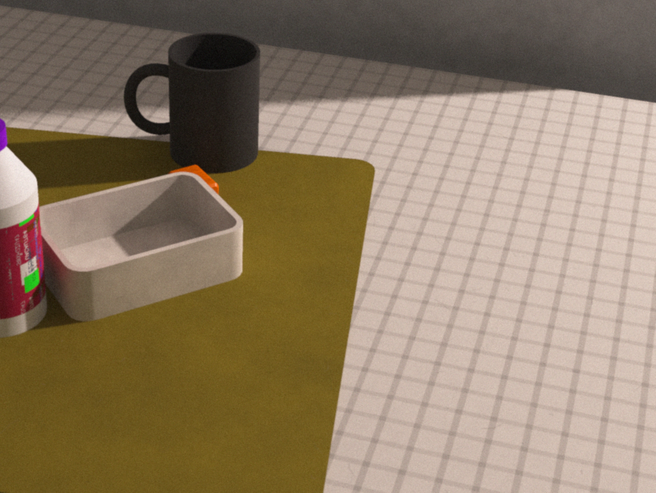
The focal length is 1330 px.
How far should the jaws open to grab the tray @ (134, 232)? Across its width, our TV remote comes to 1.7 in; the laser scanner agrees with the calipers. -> About 5.6 in.
